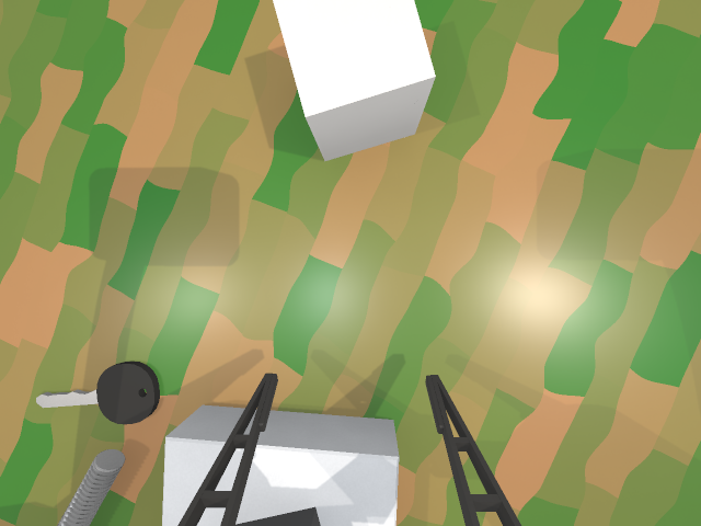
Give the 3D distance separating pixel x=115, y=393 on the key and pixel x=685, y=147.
27.1 centimetres.
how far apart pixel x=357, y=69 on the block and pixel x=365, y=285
8.1 centimetres.
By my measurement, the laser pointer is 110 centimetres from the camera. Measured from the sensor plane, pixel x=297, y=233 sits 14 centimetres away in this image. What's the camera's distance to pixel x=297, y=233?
14 centimetres.
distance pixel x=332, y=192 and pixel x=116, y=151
10.7 centimetres.
